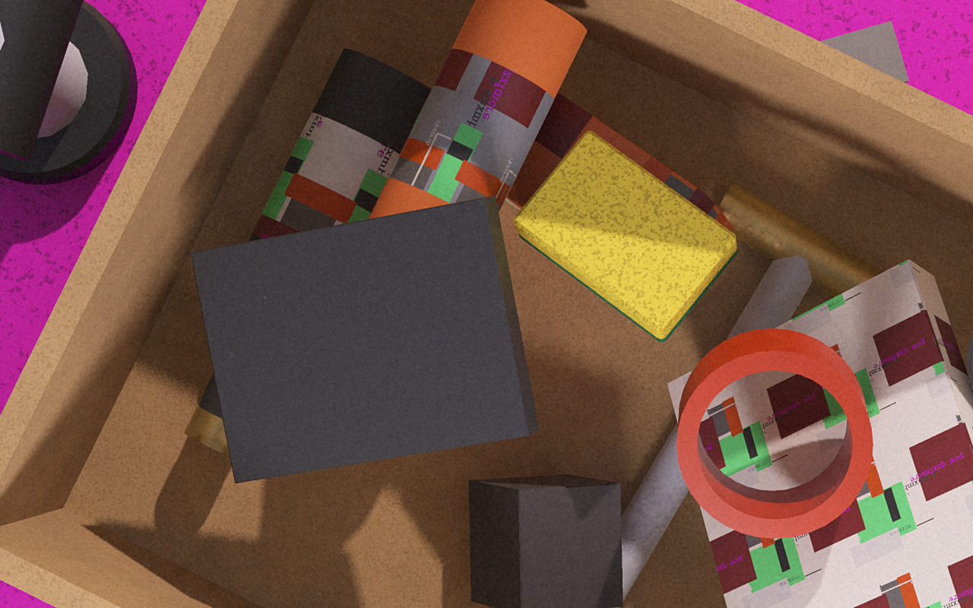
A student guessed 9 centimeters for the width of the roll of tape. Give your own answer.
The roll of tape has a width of 9.5 centimeters.
